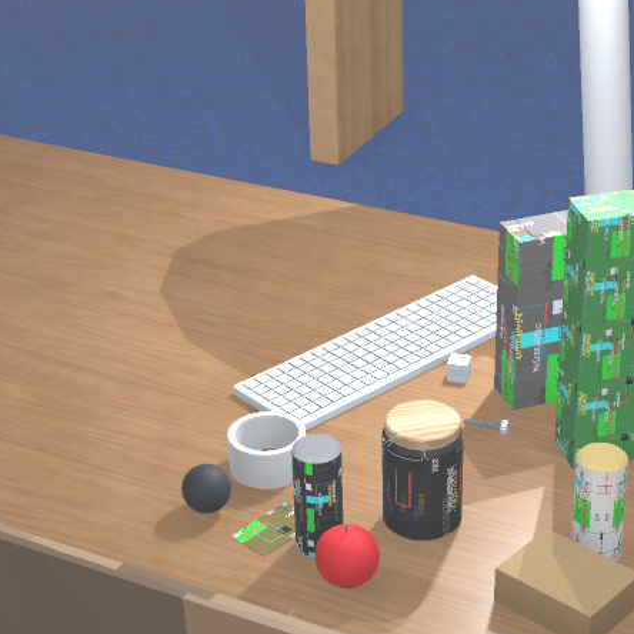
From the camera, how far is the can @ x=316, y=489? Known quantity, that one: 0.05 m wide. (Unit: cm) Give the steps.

Real size = 5.0 cm, as given
Edge pixels: (295, 496), (342, 494)
Apparent size = √((342 − 295)² + (496 − 494)²) = 47 px
Focal length ≈ 1600 px
Distance = focal length × real size ÷ apparent size = 1600 × 5.0 ÷ 47 = 170.2 cm
